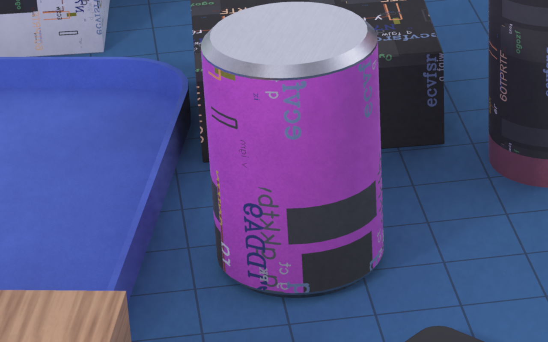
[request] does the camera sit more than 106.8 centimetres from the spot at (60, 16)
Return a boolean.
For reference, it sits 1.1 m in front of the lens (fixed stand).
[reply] True
